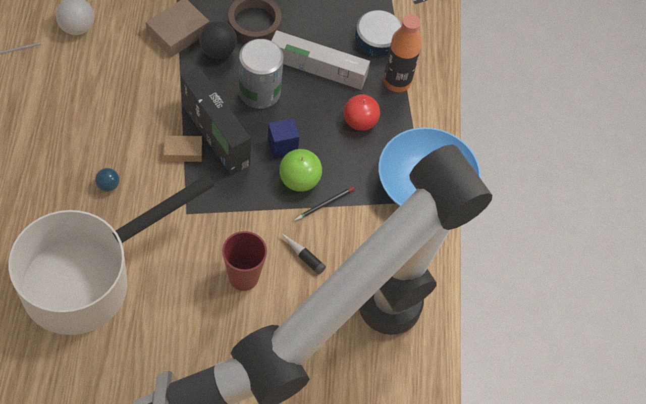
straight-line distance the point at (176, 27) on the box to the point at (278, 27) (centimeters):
18
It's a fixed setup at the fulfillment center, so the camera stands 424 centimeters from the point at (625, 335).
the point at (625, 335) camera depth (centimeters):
424
